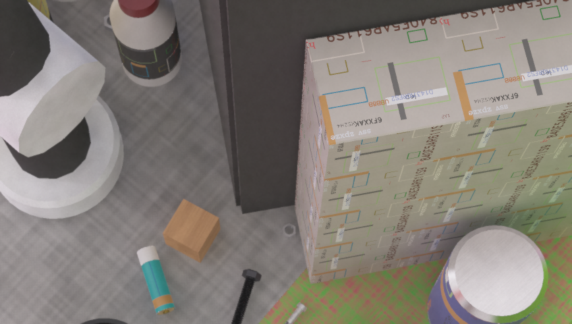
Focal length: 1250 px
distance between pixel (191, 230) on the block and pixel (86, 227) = 0.089m
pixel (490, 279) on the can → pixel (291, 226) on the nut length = 0.187m
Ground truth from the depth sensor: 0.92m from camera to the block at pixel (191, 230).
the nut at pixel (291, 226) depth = 0.949m
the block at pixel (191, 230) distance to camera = 0.92m
